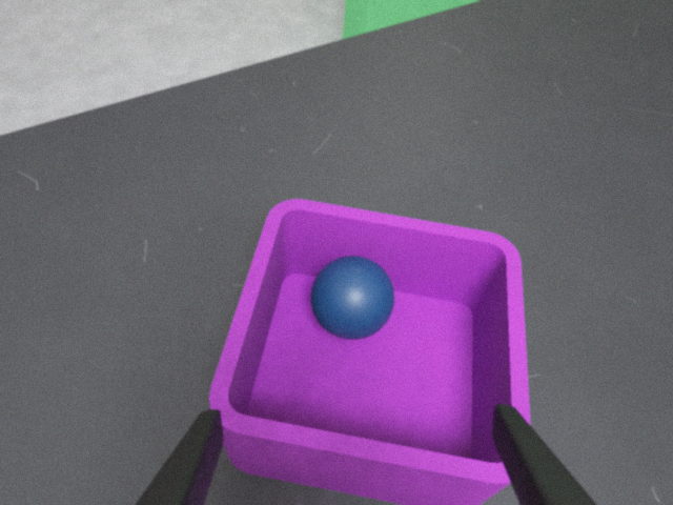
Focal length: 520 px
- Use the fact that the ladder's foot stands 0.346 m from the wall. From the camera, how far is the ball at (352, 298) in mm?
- 258mm
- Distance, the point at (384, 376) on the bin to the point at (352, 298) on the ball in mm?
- 52mm
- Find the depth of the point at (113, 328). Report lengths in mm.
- 288mm
